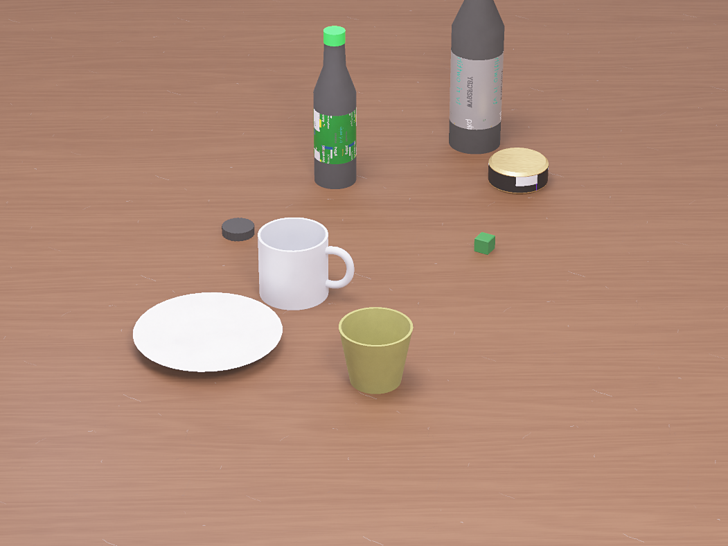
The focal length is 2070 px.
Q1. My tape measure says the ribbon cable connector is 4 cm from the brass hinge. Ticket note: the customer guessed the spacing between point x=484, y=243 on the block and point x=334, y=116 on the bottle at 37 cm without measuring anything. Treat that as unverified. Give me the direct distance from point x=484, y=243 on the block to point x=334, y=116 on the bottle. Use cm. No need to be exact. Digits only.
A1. 29

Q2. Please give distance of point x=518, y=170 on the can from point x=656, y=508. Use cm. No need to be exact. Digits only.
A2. 75

